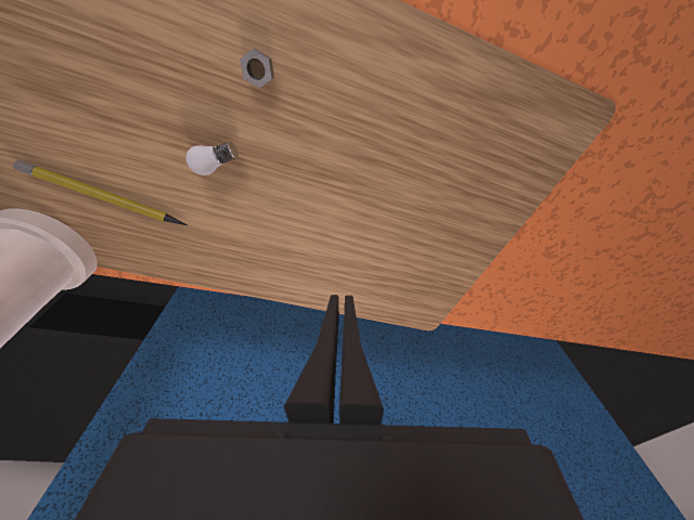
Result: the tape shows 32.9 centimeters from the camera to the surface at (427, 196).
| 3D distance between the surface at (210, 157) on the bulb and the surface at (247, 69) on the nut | 8.7 centimeters |
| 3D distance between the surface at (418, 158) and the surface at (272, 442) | 28.7 centimeters |
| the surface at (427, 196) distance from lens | 32.9 centimeters |
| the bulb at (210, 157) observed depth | 27.1 centimeters |
